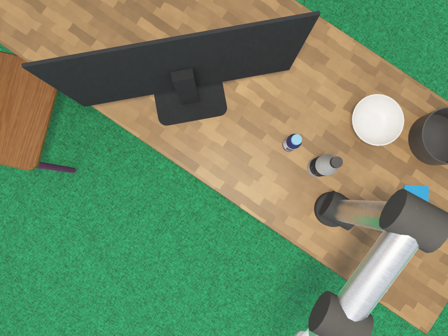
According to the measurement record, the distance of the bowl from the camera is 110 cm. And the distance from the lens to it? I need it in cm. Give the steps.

Depth = 110.0 cm (your figure)
Answer: 110.0 cm
